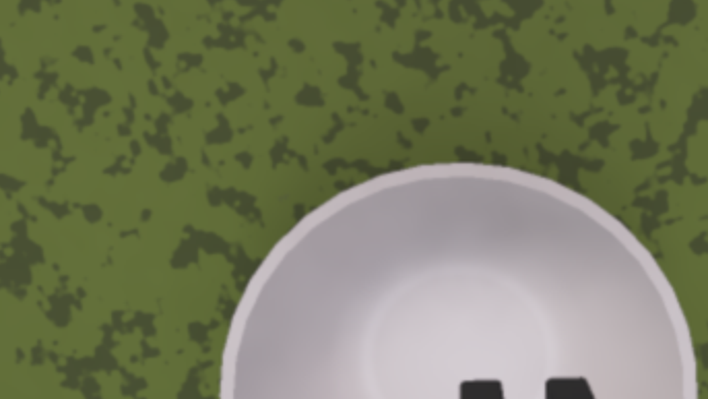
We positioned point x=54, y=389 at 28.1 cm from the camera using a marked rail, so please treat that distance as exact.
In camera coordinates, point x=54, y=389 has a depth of 28.1 cm.
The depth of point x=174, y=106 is 25.8 cm.
